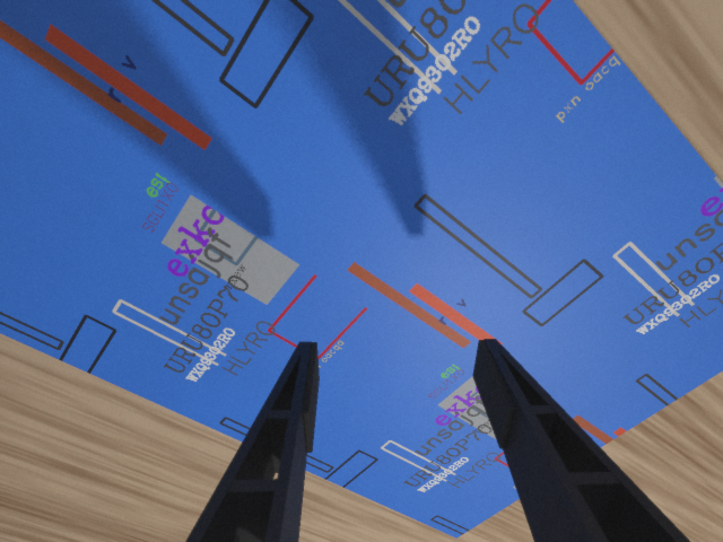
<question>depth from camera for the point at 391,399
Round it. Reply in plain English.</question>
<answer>The point at 391,399 sits 0.15 metres from the camera.</answer>
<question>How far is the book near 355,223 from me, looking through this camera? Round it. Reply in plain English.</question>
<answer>The book near 355,223 sits 0.11 metres from the camera.</answer>
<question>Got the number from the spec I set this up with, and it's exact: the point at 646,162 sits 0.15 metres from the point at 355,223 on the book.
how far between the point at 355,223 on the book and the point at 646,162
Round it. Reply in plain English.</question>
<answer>Measured point to point, the point at 355,223 on the book and the point at 646,162 are 0.15 metres apart.</answer>
